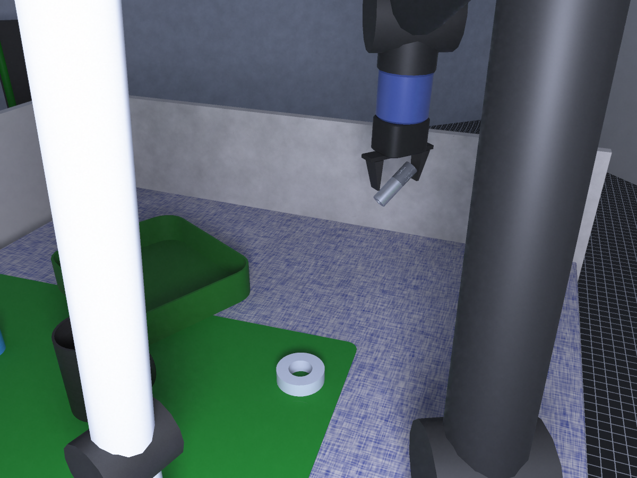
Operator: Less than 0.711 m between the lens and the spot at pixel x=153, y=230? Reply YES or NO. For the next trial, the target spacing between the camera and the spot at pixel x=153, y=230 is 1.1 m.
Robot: NO
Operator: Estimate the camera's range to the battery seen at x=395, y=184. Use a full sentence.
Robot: The battery seen at x=395, y=184 has a depth from the camera of 0.796 m.
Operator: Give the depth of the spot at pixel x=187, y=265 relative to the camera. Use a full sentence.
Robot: Measured from the camera, the spot at pixel x=187, y=265 is 1.022 m away.
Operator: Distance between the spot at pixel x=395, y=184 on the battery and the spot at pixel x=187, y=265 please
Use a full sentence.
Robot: The distance from the spot at pixel x=395, y=184 on the battery to the spot at pixel x=187, y=265 is 0.432 m.
